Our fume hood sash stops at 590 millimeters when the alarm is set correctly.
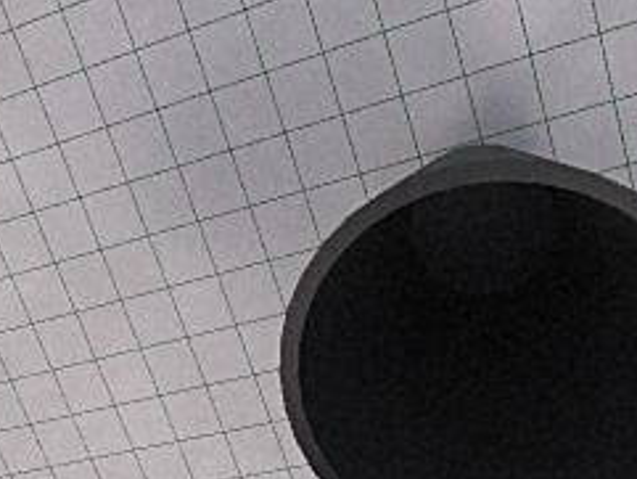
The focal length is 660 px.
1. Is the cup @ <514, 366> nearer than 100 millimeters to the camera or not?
No.
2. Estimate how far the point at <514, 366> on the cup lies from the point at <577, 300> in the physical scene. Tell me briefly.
About 22 millimeters, straight-line.
